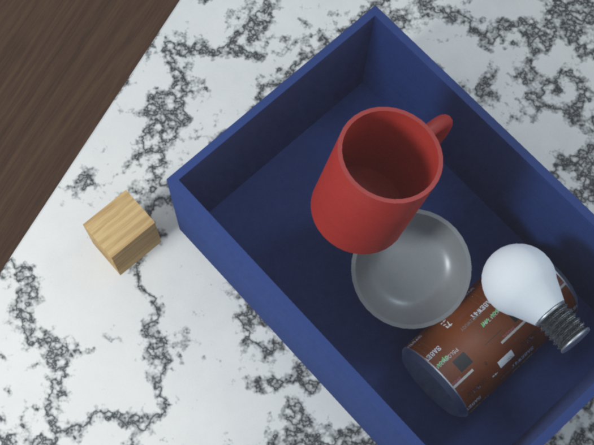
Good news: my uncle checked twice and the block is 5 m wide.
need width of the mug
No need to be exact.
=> Approximately 7 centimetres.
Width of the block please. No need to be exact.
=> I think there's been a mix-up: it looks like 5 centimetres, not 5 m.
